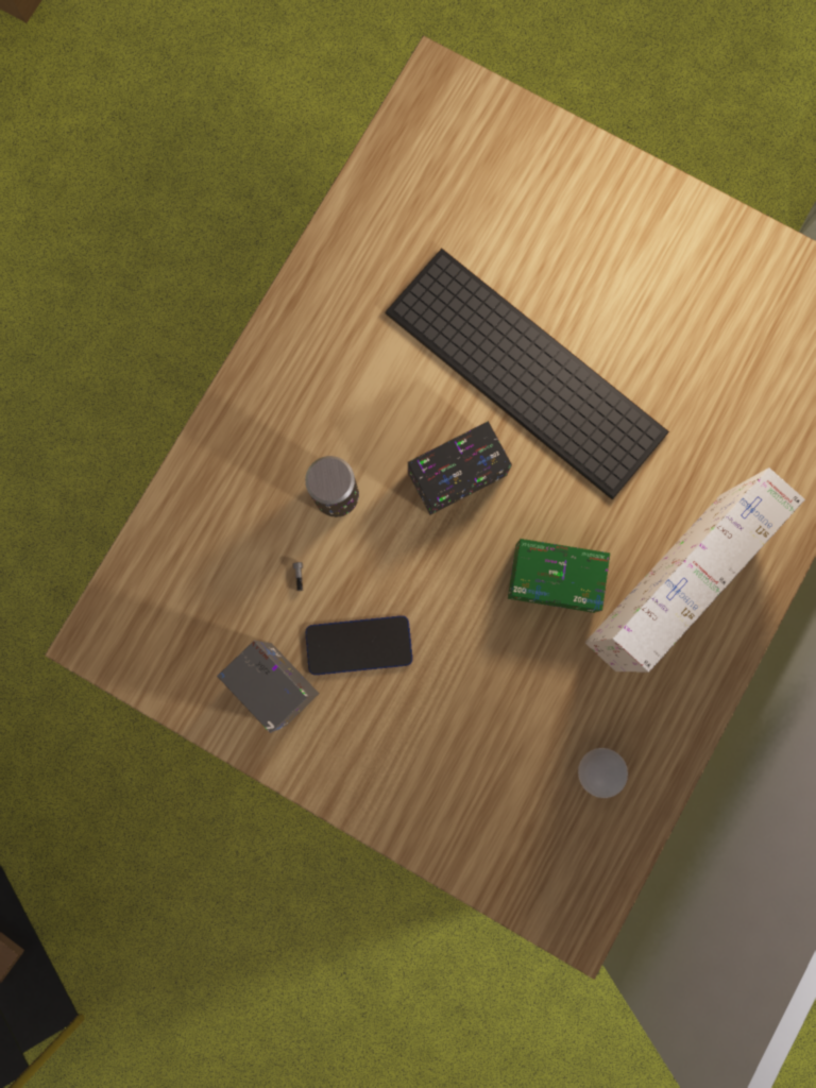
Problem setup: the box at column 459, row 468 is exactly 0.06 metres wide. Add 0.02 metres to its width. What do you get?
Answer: That would be 0.08 metres.
